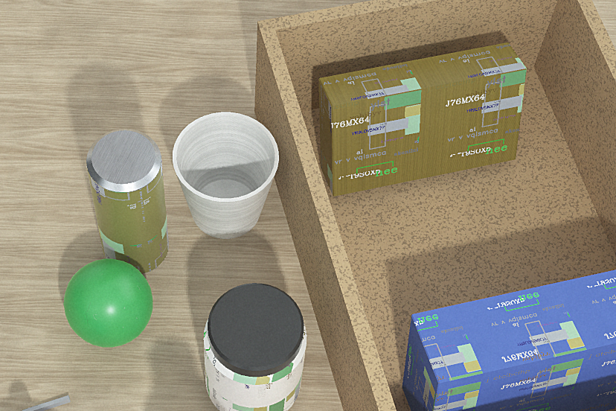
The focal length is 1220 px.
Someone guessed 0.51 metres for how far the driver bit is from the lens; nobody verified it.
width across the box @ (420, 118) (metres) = 0.098
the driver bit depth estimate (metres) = 0.912
